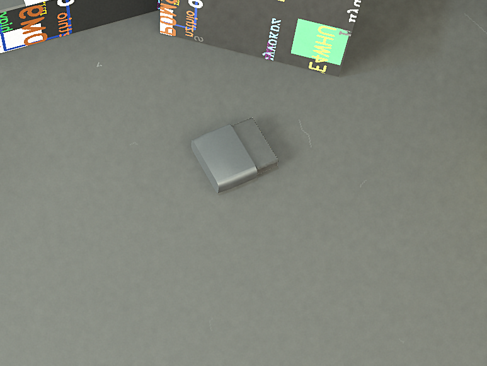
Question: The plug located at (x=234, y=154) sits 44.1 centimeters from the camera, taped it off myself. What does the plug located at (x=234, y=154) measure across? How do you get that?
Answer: Distance ≈ 44.1 cm, as given
Opposite edges: (202, 169), (264, 138)
Span in the image = √((264 − 202)² + (169 − 138)²) = 69 px
Focal length ≈ 1020 px
Physical span = distance × span in the image ÷ focal length = 44.1 × 69 ÷ 1020 = 3.0 cm
